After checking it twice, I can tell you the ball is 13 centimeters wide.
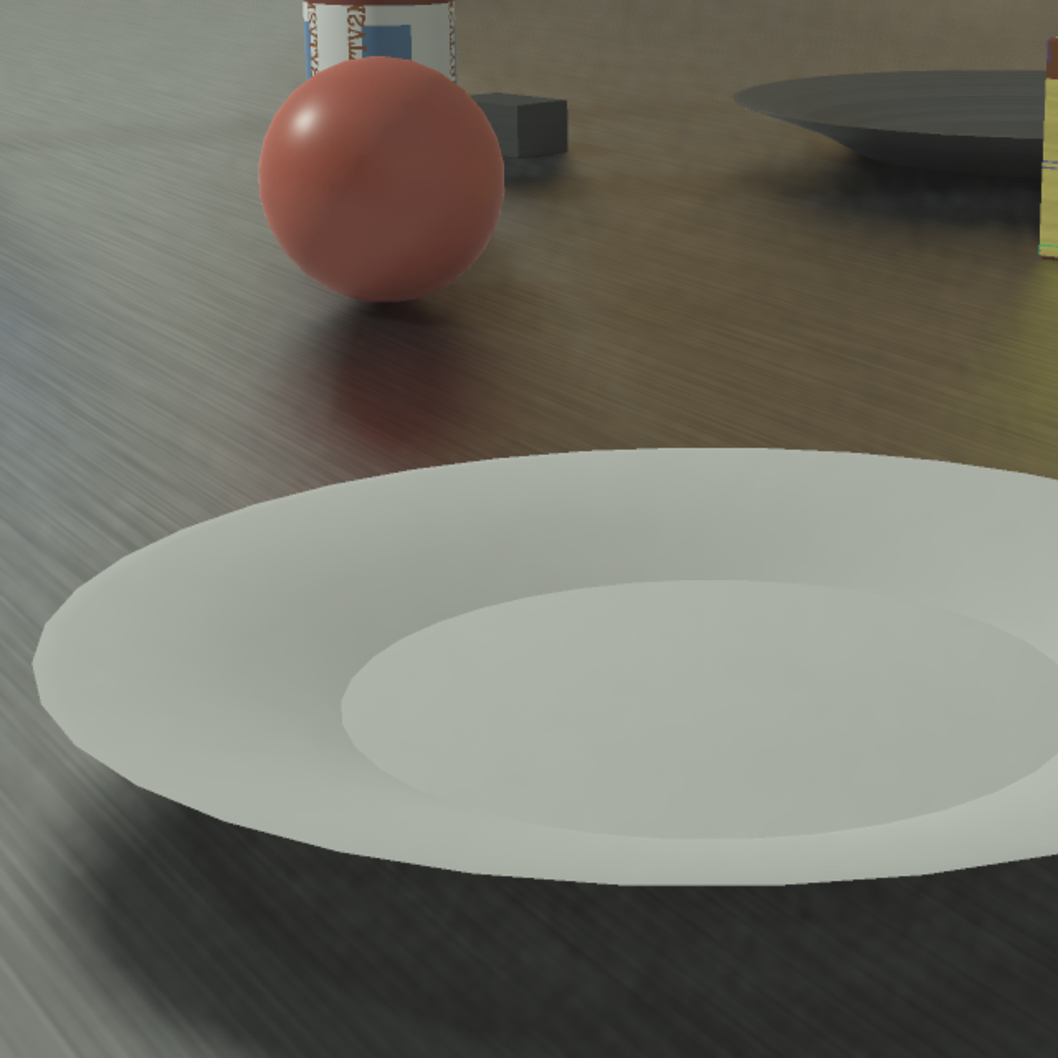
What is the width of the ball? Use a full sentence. The width of the ball is 13 centimeters.
